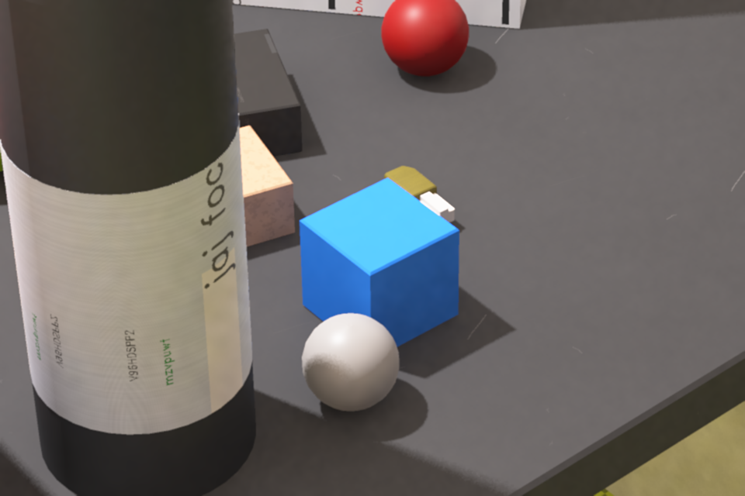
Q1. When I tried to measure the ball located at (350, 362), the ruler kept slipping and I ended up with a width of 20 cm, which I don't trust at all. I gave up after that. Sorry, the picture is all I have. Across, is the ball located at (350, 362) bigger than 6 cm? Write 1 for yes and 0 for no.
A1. 0

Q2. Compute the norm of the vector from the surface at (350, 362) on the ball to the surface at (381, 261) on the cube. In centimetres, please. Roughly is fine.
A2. approximately 5 cm

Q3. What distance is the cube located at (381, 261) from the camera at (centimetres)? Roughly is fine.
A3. approximately 100 cm

